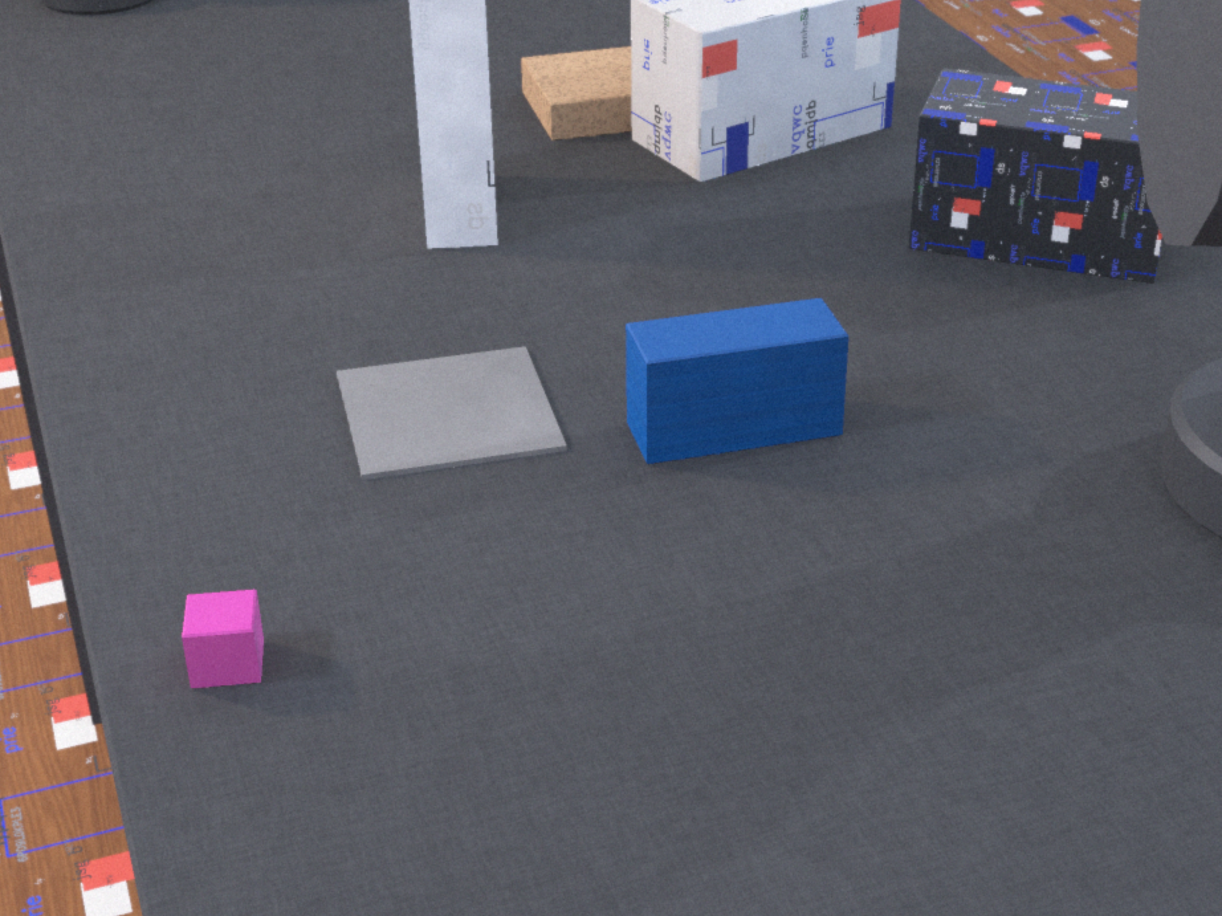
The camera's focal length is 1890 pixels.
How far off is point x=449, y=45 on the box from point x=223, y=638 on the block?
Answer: 35.6 cm
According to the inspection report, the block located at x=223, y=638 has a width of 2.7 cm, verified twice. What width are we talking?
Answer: 2.7 cm
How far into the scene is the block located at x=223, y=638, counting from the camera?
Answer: 65.7 cm
